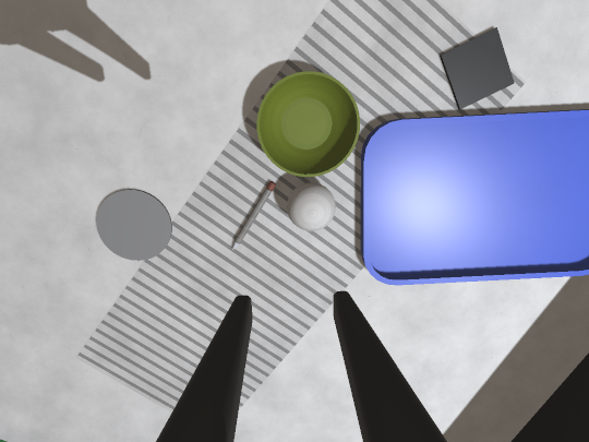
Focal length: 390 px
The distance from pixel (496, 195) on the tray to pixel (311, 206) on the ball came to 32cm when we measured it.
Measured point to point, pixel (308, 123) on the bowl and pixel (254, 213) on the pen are 16.7cm apart.
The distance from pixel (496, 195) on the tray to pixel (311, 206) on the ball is 32cm.
